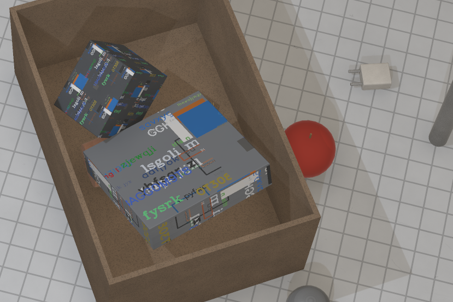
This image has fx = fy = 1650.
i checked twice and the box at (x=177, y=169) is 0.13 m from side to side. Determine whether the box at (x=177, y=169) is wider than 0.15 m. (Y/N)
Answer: N
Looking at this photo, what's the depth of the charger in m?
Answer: 1.64 m from the camera.
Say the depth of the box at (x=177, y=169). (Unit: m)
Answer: The camera is 1.47 m from the box at (x=177, y=169).
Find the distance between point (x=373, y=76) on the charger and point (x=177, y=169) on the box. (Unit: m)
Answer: 0.27 m
